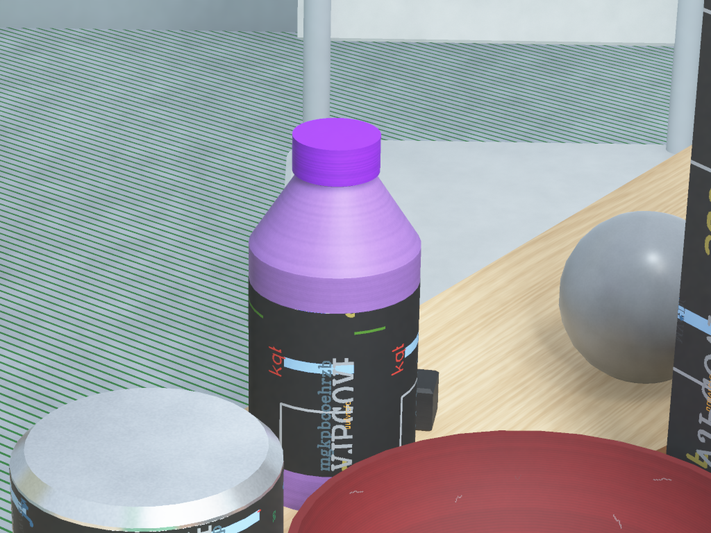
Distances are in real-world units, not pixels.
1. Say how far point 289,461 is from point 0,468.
~77.2 inches
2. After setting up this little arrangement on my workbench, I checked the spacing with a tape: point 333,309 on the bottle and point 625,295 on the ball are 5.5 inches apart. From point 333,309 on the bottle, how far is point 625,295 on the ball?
5.5 inches
